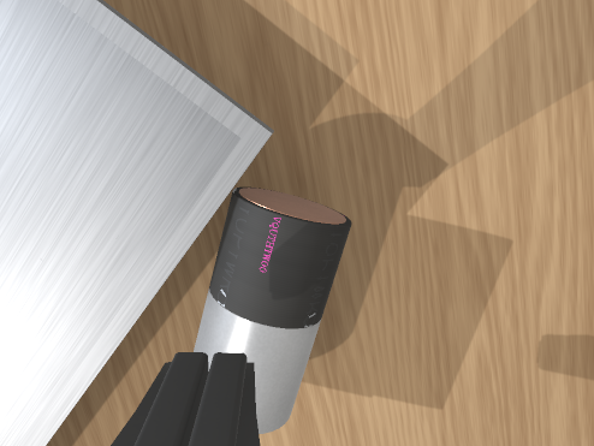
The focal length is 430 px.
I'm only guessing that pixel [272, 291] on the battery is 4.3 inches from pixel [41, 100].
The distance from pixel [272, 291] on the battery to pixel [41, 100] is 3.4 inches.
